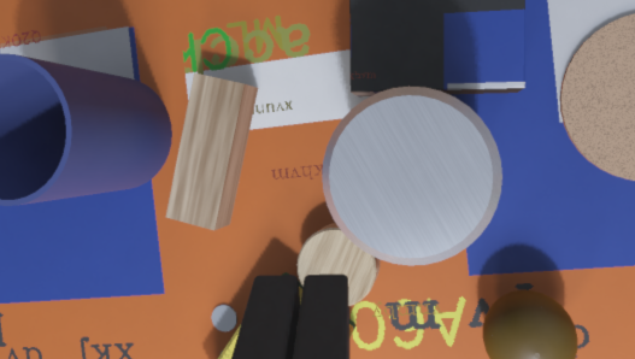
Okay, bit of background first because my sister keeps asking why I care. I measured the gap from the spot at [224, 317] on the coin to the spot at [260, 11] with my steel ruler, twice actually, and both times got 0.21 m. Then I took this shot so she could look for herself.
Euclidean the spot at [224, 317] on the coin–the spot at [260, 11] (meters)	0.21
